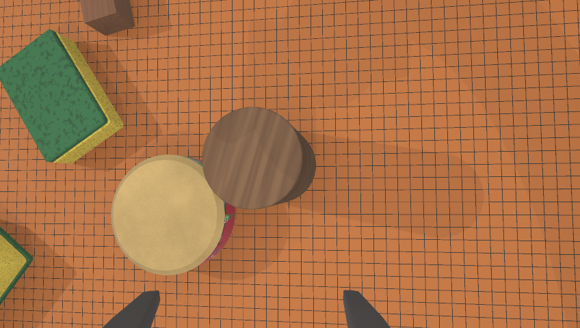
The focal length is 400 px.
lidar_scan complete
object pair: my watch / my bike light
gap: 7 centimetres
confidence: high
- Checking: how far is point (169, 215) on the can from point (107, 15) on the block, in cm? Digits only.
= 16
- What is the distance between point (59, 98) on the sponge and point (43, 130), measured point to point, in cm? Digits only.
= 3
